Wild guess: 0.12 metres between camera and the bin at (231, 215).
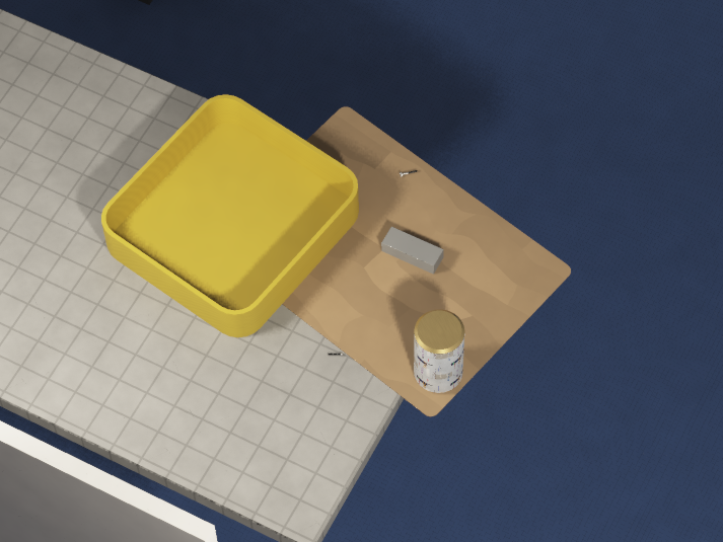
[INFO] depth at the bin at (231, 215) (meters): 3.12
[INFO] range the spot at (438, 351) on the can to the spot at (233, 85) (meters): 1.61
